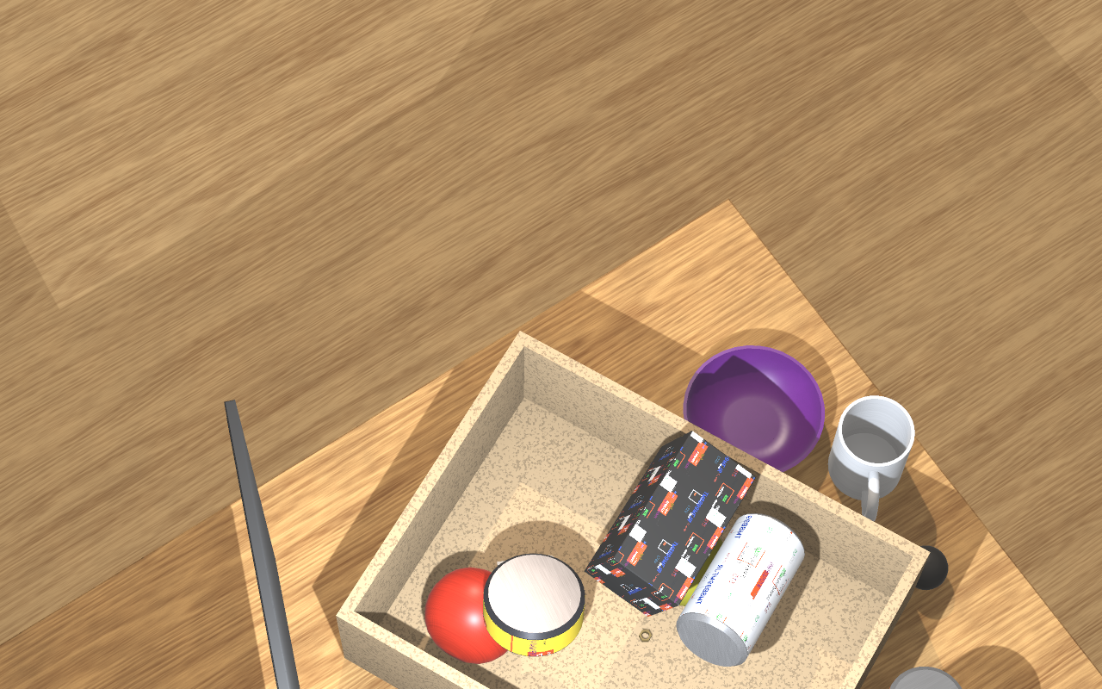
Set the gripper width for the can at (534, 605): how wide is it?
0.3 feet
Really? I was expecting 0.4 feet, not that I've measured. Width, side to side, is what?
0.3 feet
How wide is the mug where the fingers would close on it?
0.2 feet
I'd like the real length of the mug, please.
0.3 feet
